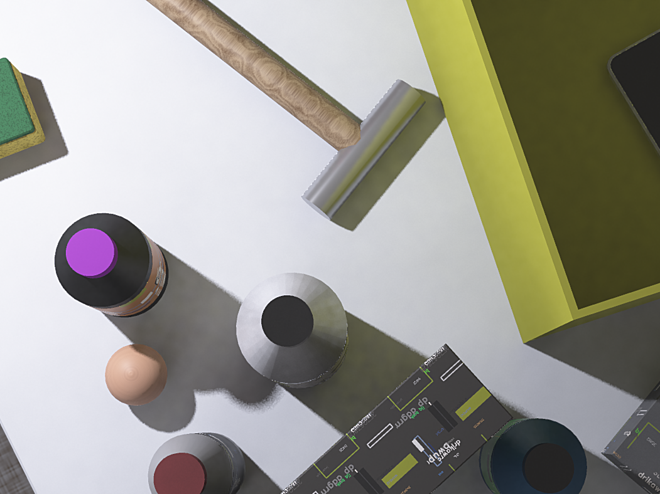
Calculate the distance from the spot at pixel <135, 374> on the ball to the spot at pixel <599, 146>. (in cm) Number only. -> 36.9
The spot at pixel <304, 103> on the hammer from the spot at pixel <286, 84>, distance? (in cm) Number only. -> 1.9
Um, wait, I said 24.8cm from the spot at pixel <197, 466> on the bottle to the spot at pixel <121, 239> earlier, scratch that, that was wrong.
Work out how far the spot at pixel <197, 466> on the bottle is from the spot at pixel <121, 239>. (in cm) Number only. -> 16.2
